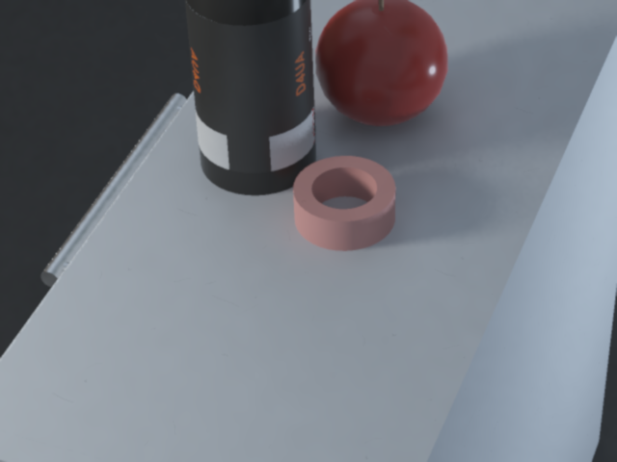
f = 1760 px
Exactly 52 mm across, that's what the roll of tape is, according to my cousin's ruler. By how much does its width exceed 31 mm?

That would be 21 mm.

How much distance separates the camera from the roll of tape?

902 mm.

